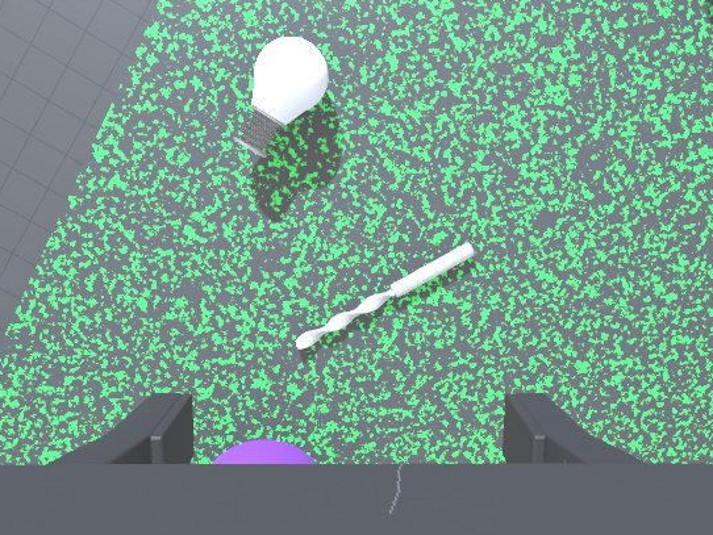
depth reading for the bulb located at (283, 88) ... 0.17 m
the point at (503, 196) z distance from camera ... 0.2 m
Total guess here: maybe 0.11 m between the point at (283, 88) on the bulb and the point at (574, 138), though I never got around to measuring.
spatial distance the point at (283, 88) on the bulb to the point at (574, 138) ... 0.1 m
